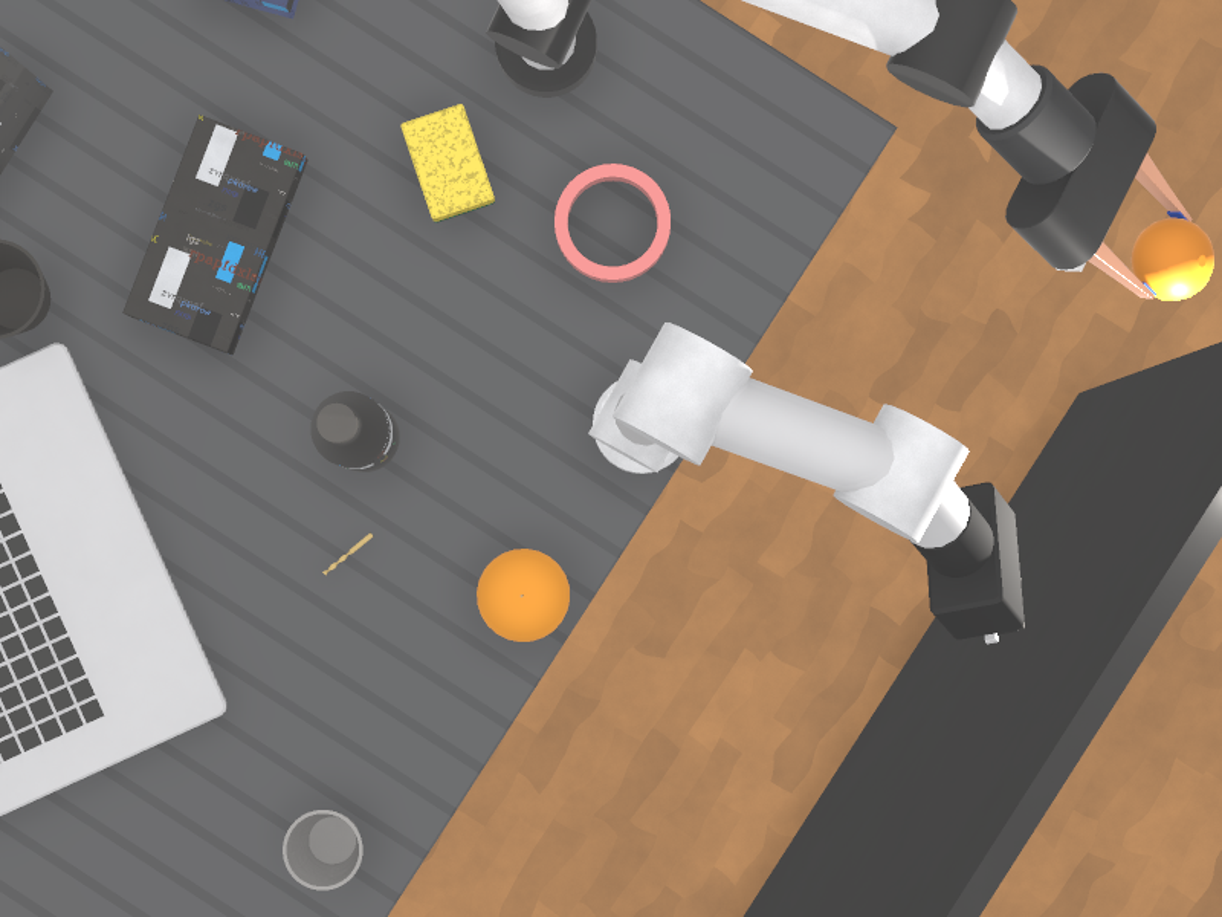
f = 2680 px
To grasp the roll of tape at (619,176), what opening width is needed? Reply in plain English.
10 centimeters wide.
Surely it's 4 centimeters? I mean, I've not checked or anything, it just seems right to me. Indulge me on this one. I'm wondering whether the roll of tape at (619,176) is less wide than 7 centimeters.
no
